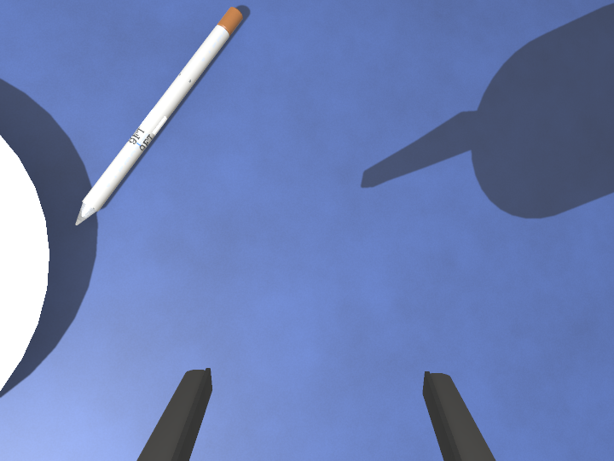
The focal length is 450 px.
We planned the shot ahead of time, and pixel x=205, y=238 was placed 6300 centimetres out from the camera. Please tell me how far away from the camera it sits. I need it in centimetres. Roughly 23.7 centimetres. The 6300 centimetres figure must have the wrong number or unit.
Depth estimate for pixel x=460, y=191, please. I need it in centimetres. Somewhere near 26.4 centimetres.
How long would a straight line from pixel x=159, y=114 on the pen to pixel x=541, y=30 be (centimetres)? About 24.4 centimetres apart.
